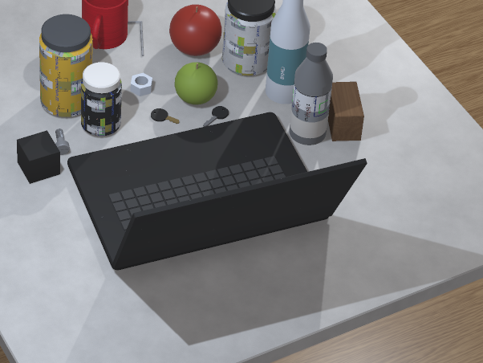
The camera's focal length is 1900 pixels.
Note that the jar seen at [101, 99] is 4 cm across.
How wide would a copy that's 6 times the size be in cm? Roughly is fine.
24 cm
